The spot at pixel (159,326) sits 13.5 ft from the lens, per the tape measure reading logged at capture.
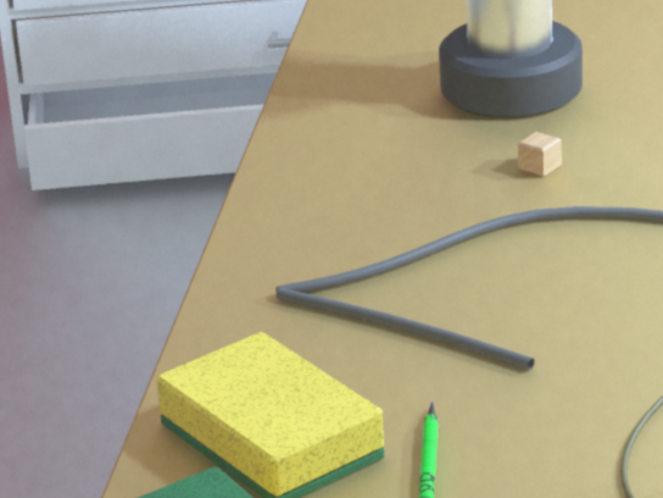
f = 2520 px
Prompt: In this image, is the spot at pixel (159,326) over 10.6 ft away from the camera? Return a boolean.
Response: true

